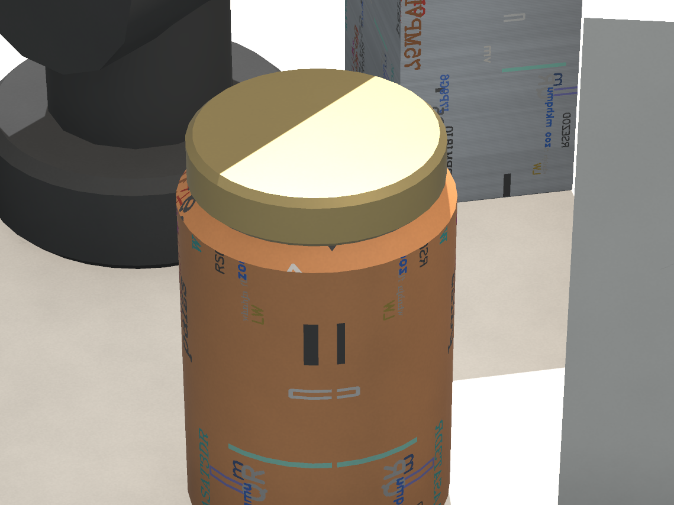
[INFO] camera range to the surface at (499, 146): 0.95 m.
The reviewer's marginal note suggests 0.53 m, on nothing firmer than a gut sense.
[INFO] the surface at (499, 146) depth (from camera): 0.95 m.
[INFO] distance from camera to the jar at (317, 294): 0.74 m.
